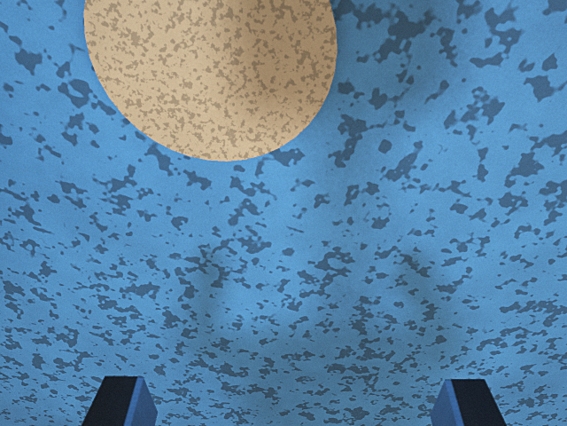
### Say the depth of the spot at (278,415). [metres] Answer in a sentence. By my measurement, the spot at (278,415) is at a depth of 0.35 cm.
I think there's been a mix-up: it looks like 0.348 m, not 0.35 cm.

